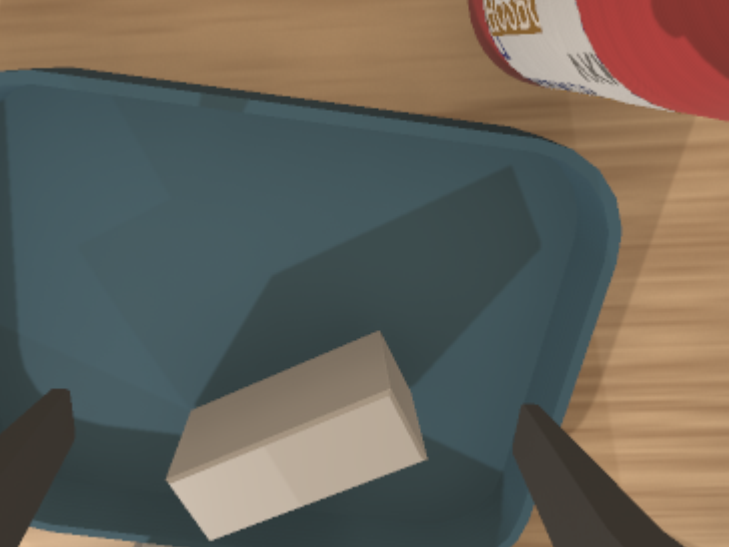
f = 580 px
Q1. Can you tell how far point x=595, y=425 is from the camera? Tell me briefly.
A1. Somewhere near 20 cm.

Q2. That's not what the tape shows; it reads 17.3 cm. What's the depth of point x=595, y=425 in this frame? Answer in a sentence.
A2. I'll go with the given 17.3 cm.

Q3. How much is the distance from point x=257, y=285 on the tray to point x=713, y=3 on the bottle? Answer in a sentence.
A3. It comes to 11.1 cm.

